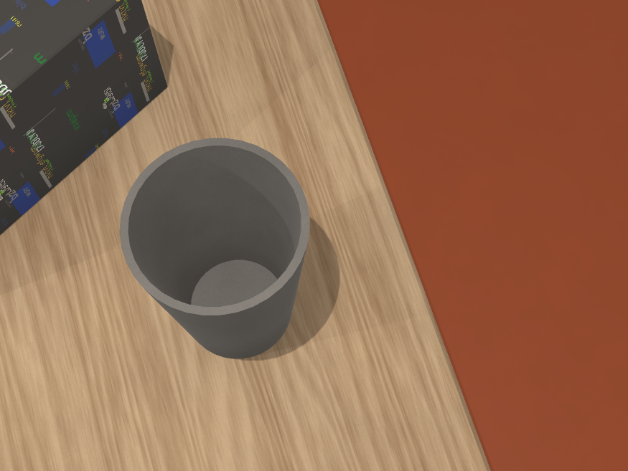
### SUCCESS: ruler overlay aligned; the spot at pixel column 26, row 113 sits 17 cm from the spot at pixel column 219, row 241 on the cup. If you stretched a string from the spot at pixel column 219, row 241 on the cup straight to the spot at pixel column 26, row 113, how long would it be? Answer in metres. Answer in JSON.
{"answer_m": 0.17}

